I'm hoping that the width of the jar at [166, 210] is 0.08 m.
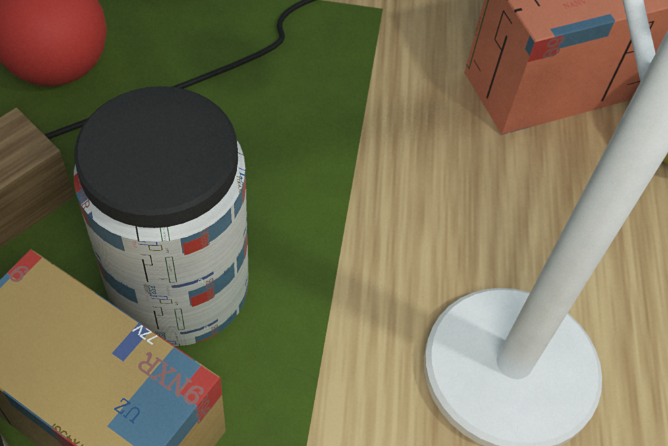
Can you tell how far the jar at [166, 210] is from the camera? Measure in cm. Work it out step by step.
True size ≈ 8.5 cm
Edges: (90, 239), (245, 191)
Apparent size = sqrt((245 - 90)^2 + (239 - 191)^2) = 162 px
Focal length ≈ 890 px
Depth = focal length * true size / apparent size = 890 * 8.5 / 162 = 46.7 cm
